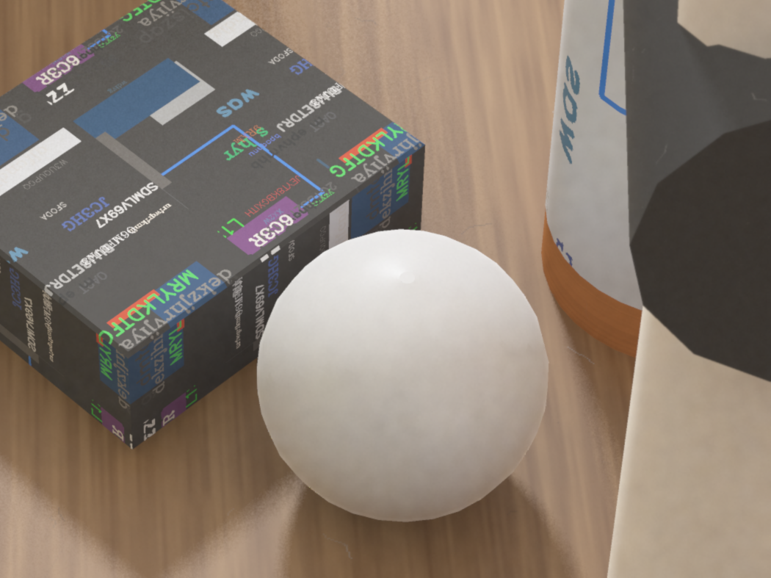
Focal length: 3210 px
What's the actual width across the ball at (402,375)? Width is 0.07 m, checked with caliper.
0.07 m
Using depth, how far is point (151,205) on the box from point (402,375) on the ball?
0.103 m
